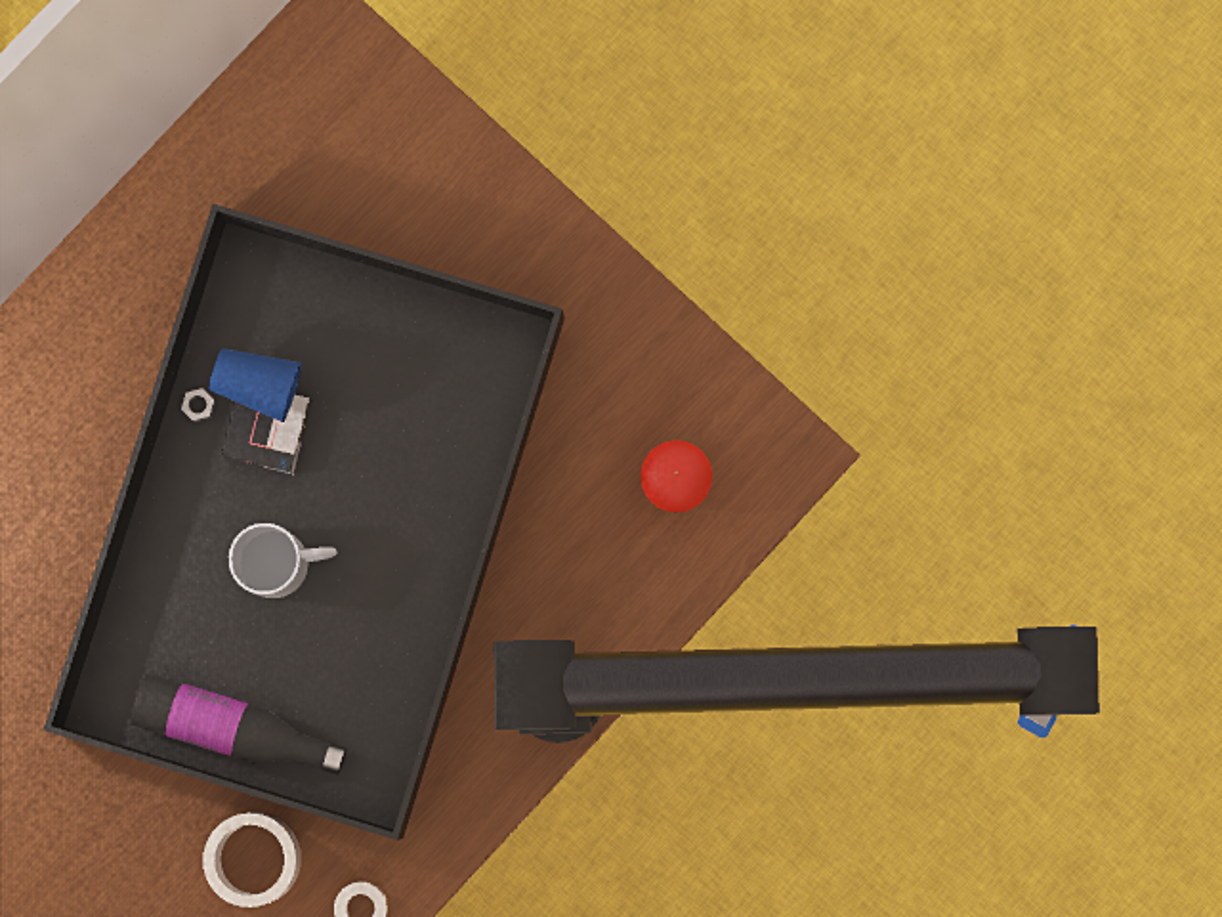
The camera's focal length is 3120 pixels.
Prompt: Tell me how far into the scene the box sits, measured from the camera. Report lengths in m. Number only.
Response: 3.43

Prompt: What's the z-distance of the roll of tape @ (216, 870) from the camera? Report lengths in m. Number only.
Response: 3.37

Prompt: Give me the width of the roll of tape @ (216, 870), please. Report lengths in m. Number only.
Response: 0.1

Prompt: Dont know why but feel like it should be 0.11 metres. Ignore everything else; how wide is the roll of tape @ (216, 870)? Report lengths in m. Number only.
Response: 0.1

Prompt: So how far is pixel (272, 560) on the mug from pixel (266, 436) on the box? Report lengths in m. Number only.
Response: 0.14

